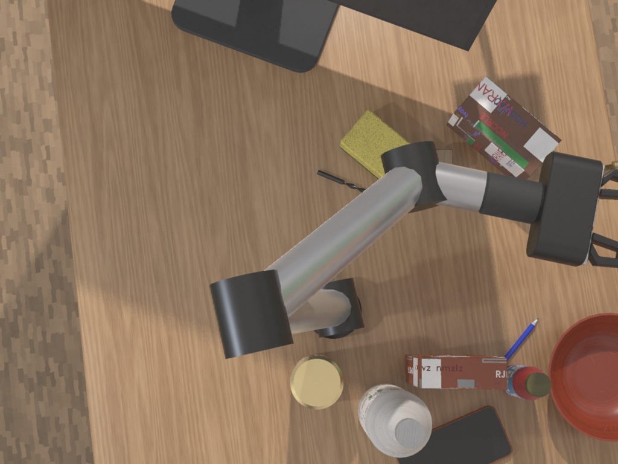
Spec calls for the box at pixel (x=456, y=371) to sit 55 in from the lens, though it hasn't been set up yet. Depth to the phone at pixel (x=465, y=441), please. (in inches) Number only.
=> 49
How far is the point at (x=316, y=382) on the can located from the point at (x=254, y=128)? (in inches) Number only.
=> 14.9
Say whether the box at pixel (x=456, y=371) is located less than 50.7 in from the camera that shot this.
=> yes
